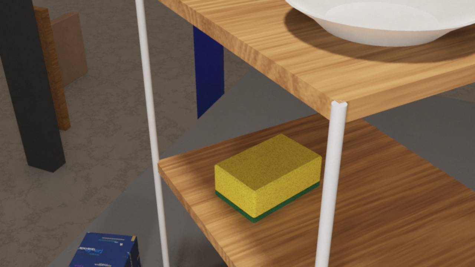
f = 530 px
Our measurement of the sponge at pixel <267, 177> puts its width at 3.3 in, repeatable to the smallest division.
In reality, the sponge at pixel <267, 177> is 3.3 in wide.
